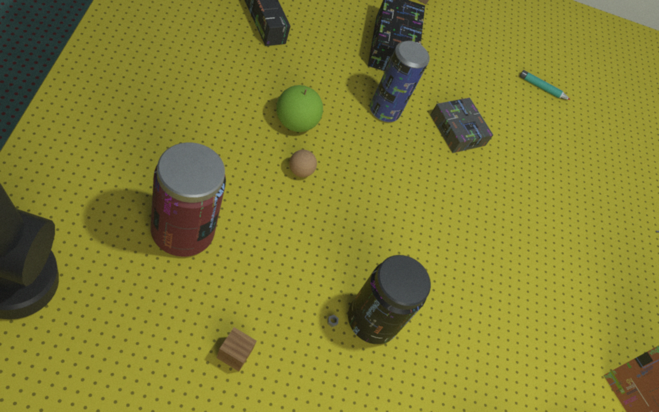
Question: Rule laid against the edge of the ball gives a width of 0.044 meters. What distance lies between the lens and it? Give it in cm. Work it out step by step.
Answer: Physical size ≈ 4.4 cm (given)
Endpoints: (289, 163), (316, 163)
Size in the image = 316 − 289 = 27 px
Focal length ≈ 670 px
Distance from the camera = focal length × physical size / size in the image = 670 × 4.4 / 27 = 109.2 cm
